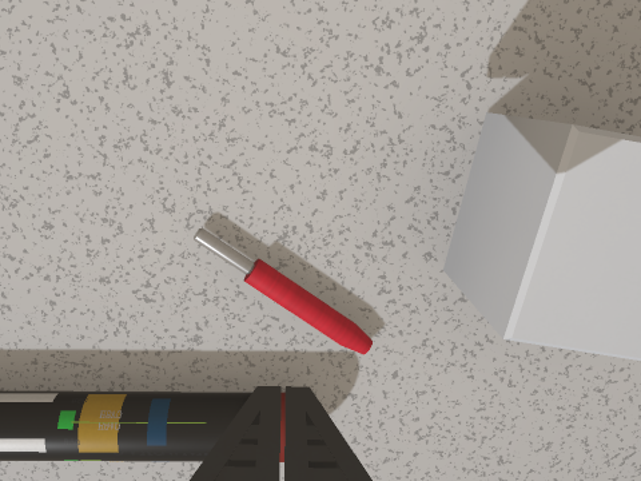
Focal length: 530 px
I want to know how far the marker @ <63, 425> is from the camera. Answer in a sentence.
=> The marker @ <63, 425> has a depth from the camera of 138 millimeters.
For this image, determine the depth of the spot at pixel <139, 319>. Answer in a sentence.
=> The spot at pixel <139, 319> has a depth from the camera of 149 millimeters.
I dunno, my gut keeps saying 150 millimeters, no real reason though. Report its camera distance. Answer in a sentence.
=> The z-distance from the camera to the spot at pixel <139, 319> is 149 millimeters.
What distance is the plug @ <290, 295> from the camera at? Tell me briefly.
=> Measured from the camera, the plug @ <290, 295> is 142 millimeters away.
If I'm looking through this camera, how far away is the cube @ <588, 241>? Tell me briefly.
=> The depth at the cube @ <588, 241> is 104 millimeters.
